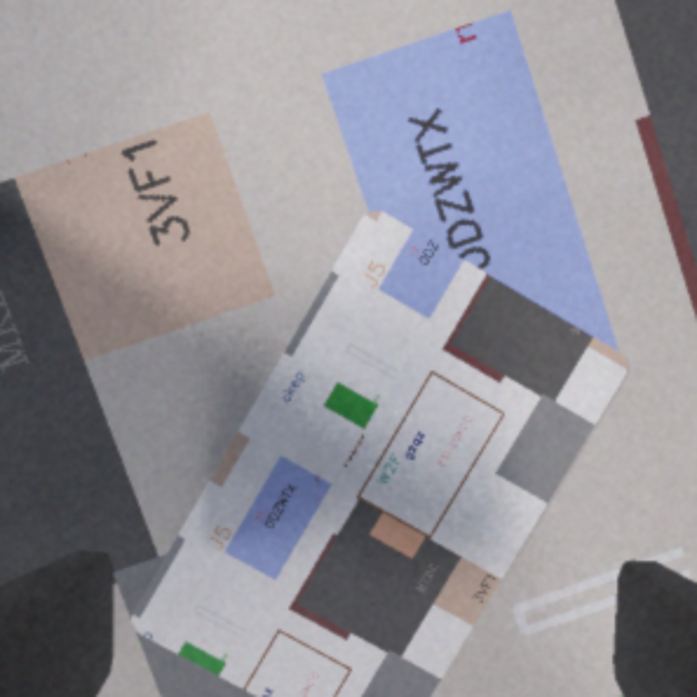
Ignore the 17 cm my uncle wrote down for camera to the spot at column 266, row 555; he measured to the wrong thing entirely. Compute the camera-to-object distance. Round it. 14 cm.
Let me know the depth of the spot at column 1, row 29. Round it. 13 cm.
